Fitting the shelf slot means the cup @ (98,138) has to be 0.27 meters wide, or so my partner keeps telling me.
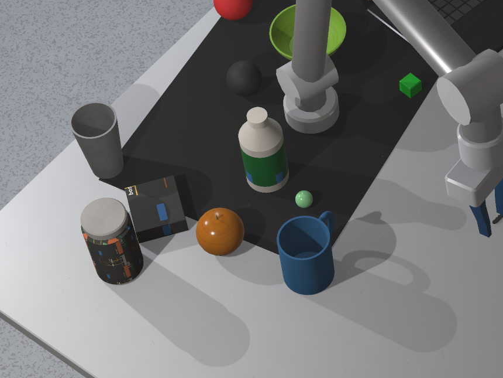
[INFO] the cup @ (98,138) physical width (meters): 0.06
